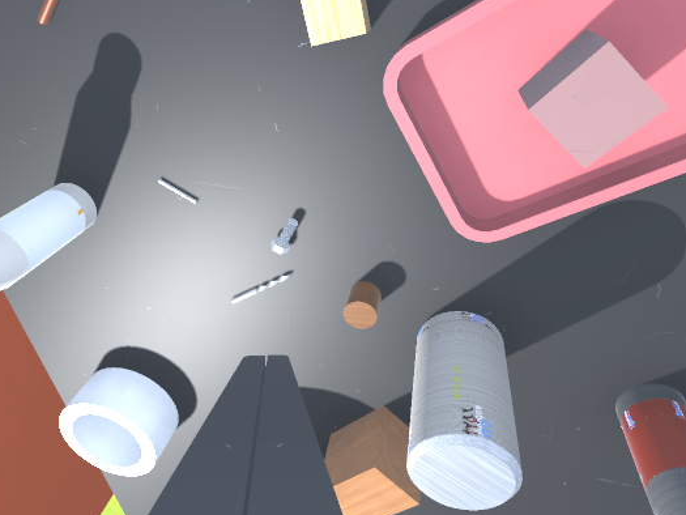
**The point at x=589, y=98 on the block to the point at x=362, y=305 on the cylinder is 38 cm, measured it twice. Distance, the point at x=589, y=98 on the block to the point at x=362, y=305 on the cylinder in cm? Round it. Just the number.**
38

